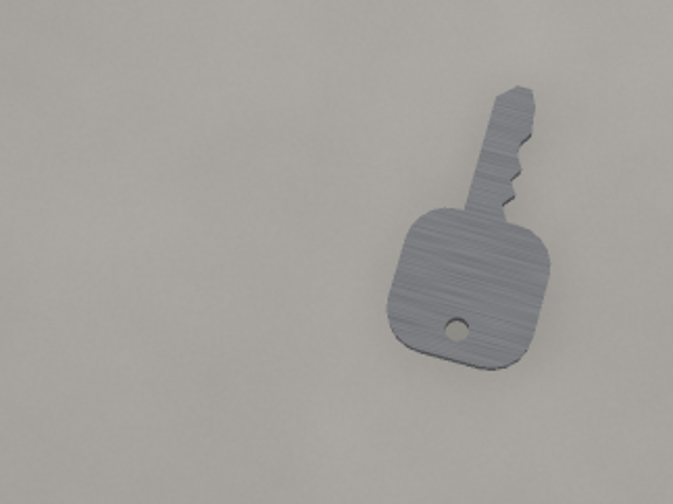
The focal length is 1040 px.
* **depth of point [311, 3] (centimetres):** 19.2
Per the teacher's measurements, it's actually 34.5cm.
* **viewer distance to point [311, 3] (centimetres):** 34.5
